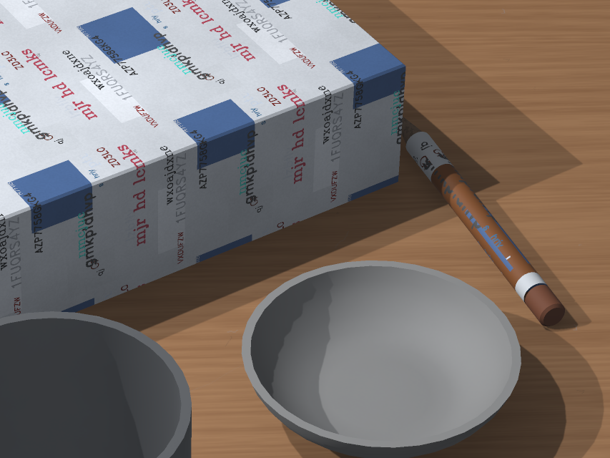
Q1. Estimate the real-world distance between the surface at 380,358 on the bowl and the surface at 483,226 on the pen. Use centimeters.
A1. The direct distance between the surface at 380,358 on the bowl and the surface at 483,226 on the pen works out to 8 centimetres.

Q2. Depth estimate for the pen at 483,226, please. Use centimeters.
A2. The distance between the lens and the pen at 483,226 is 103 centimetres.

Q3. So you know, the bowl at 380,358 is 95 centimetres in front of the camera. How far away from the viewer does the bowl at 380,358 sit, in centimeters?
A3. The camera sees the bowl at 380,358 at a depth of 95 centimetres.

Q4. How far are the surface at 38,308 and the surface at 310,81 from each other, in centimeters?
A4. A straight line from the surface at 38,308 to the surface at 310,81 would be 12 centimetres long.

